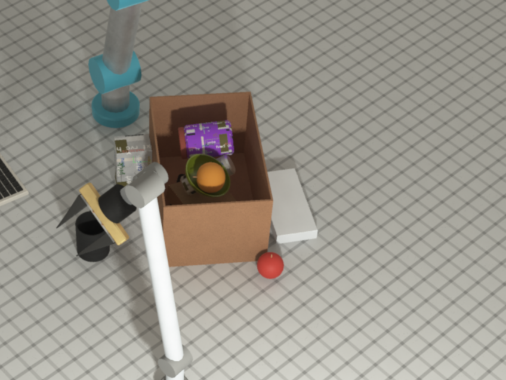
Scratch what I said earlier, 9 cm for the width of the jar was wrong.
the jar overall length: 13 cm
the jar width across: 8 cm
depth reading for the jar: 311 cm
